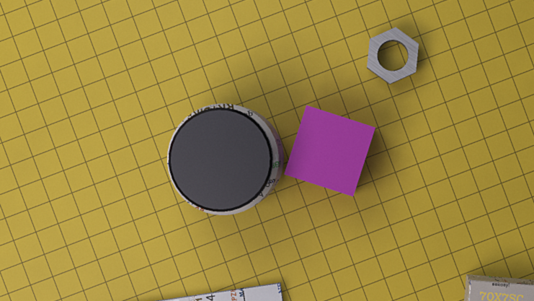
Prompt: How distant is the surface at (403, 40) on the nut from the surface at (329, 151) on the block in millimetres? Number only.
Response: 108

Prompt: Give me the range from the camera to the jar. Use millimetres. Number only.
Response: 1103

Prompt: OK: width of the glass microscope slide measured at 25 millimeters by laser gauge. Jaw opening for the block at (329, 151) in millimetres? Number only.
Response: 55

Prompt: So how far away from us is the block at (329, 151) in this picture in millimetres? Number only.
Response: 1143

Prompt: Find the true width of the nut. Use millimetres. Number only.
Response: 38

